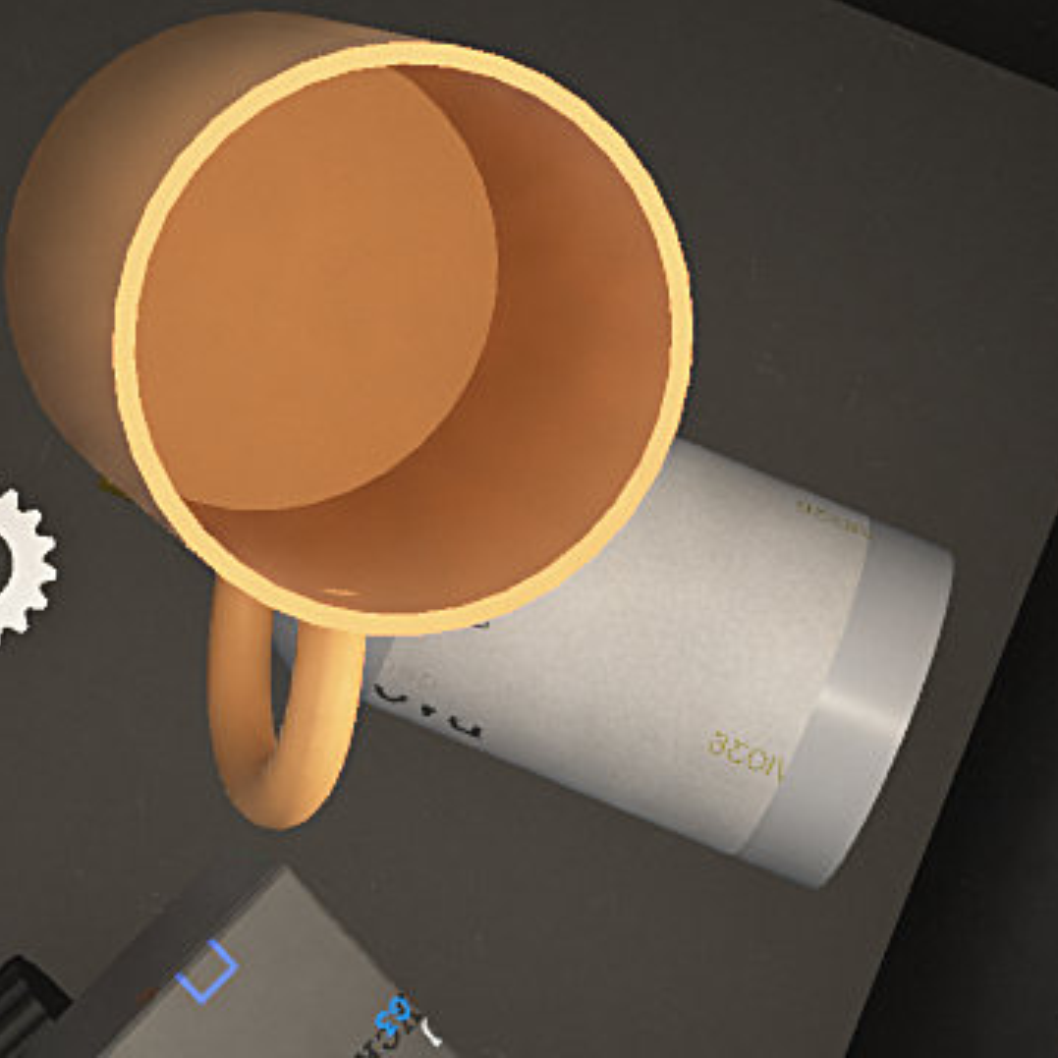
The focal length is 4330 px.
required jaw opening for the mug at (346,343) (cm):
8.6
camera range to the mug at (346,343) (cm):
69.5
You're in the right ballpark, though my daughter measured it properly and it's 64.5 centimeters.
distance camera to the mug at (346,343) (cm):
64.5
